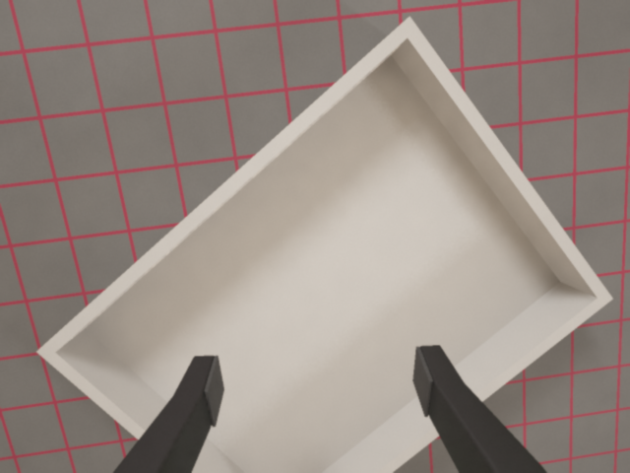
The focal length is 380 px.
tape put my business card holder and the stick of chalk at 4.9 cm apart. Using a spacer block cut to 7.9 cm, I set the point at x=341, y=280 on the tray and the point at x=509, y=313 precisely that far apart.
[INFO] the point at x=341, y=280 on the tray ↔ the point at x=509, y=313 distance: 7.9 cm
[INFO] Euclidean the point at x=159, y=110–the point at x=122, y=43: 2.7 cm
